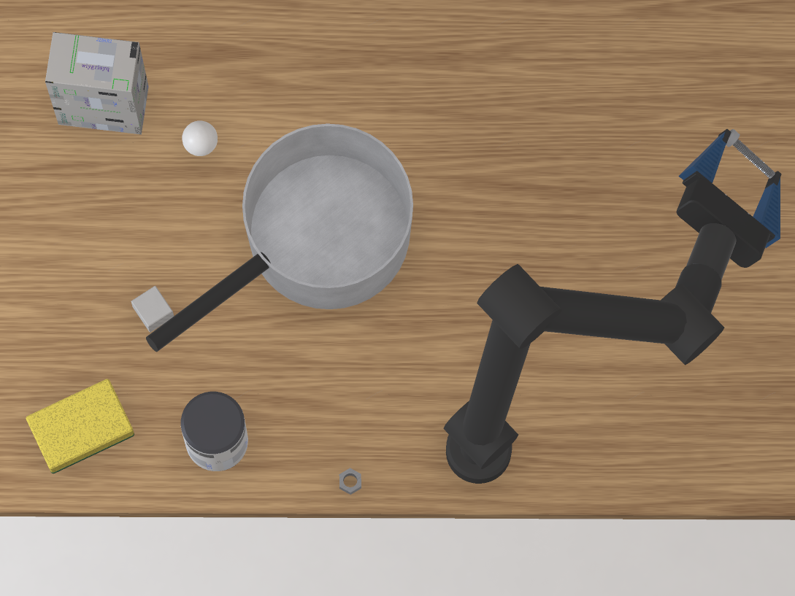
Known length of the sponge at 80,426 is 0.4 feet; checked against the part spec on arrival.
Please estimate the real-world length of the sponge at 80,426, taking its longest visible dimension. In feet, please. 0.4
